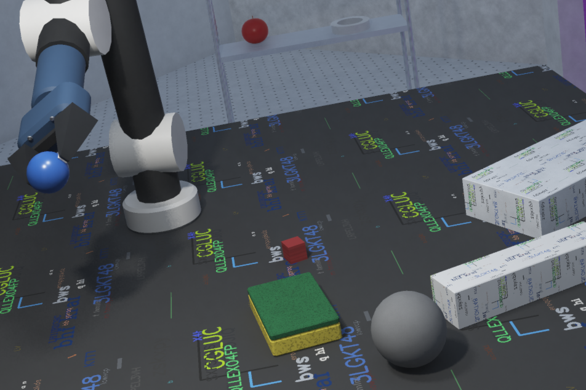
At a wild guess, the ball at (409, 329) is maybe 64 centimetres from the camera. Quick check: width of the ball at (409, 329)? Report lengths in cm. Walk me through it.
Distance from the camera ≈ 88.6 cm
Edges: (371, 329), (446, 329)
Size in pixels = 446 − 371 = 75 px
Focal length ≈ 1020 px
Physical size = distance from the camera × size in pixels / focal length = 88.6 × 75 / 1020 = 6.5 cm
